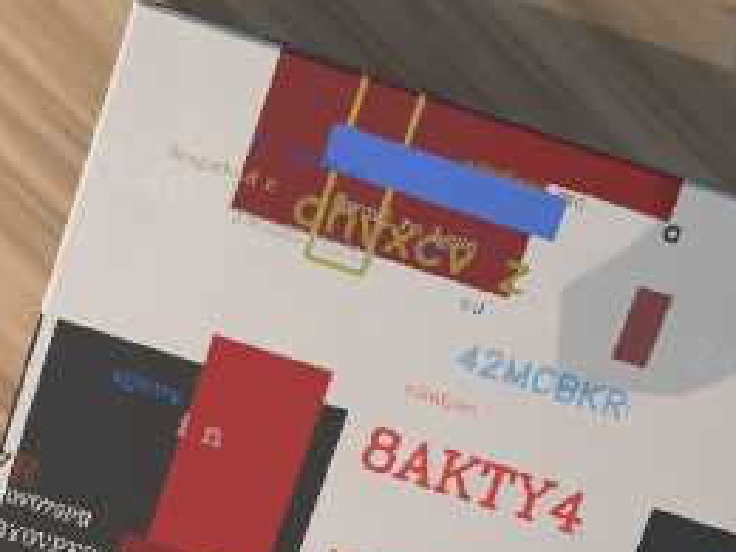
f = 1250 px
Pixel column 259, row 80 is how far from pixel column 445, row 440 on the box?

Around 6.5 centimeters, point to point.

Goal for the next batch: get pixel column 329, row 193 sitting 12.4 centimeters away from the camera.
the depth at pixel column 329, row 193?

That's 19.6 centimeters.

